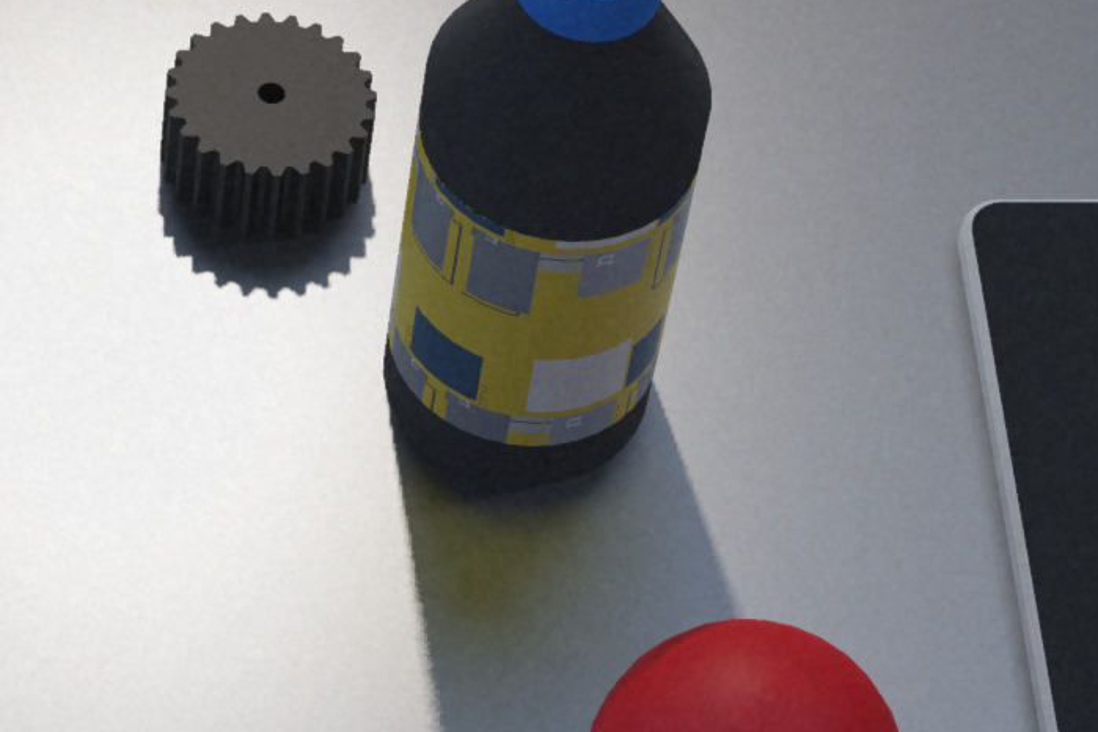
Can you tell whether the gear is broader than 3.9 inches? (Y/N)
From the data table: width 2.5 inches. N
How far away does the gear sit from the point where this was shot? 61.4 inches
